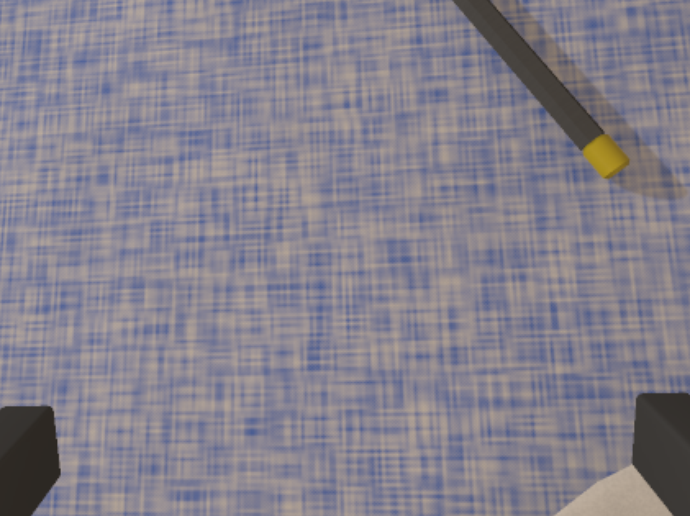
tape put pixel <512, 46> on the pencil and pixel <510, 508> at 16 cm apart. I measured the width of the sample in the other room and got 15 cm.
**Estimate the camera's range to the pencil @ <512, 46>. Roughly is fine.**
23 cm

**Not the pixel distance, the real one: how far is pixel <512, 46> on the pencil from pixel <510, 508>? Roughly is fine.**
16 cm

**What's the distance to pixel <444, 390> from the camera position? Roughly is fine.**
23 cm

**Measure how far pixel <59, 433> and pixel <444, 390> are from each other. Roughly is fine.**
14 cm

